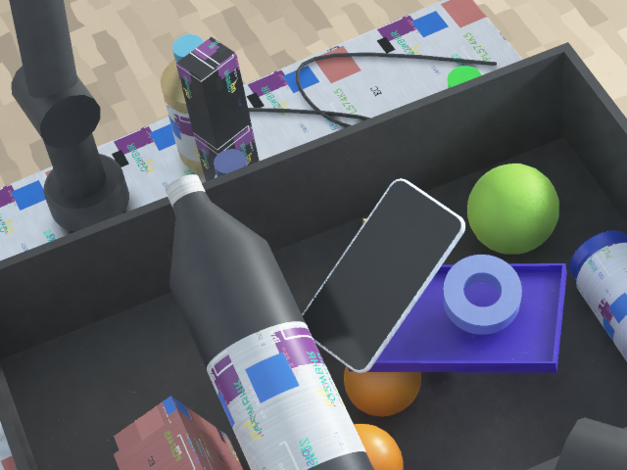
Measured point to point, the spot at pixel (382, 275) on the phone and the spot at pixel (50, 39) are 1 ft apart.
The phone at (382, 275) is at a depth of 5 ft.
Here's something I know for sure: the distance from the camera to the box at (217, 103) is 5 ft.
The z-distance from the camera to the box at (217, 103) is 5 ft.
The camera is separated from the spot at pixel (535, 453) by 5 ft.
